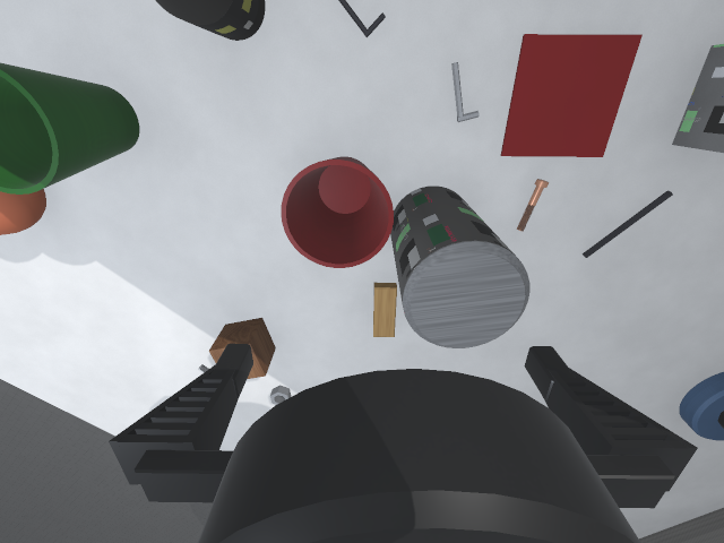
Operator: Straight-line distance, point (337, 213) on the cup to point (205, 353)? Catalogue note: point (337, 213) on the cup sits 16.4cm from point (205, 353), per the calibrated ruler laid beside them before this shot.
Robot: 16.4cm
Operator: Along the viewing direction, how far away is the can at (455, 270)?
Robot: 12.9cm
